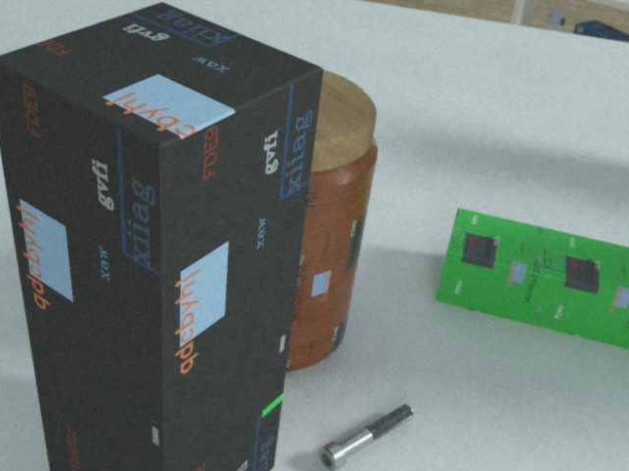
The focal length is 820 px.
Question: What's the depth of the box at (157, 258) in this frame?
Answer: 22.2 centimeters

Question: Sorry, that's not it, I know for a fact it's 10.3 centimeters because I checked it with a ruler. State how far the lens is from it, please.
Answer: 10.3 centimeters

